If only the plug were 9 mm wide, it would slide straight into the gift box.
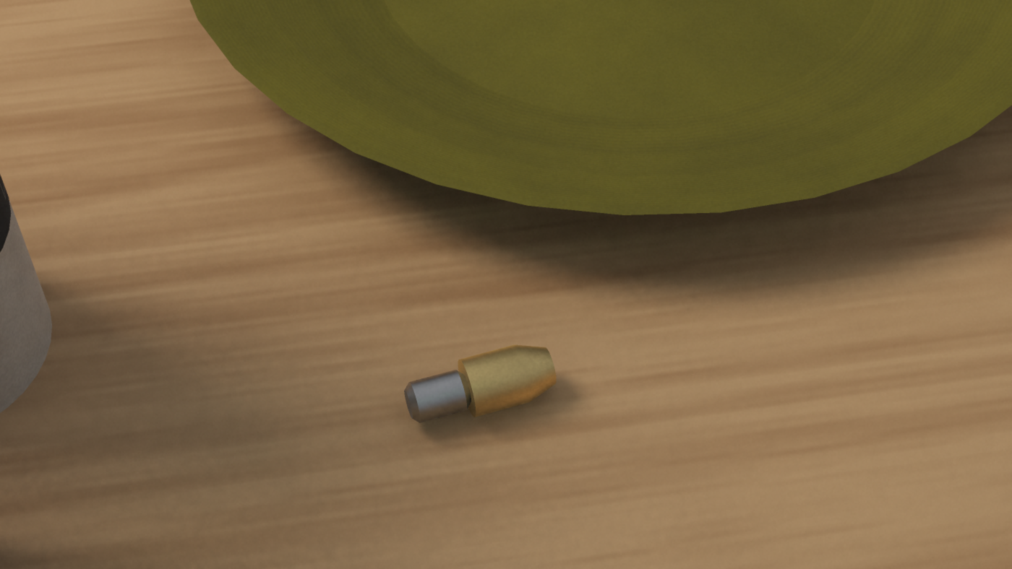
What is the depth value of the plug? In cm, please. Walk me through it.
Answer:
True size ≈ 1.3 cm
Edge pixels: (472, 356), (488, 413)
Size in the image = √((488 − 472)² + (413 − 356)²) = 59 px
Focal length ≈ 1540 px
Depth = focal length × true size ÷ size in the image = 1540 × 1.3 ÷ 59 = 33.9 cm
